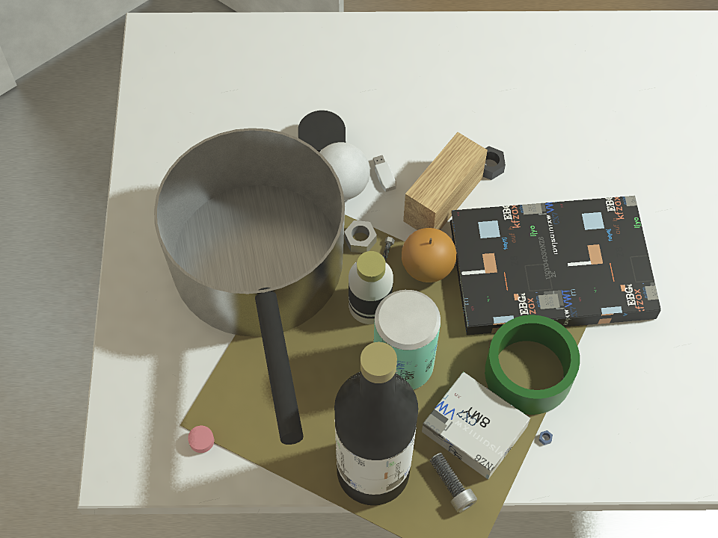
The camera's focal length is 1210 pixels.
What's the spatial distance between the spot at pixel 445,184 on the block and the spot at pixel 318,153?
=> 150 millimetres.
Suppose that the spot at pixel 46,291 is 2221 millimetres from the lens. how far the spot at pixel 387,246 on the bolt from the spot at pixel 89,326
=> 981 millimetres.
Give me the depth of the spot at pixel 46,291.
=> 2221 millimetres.
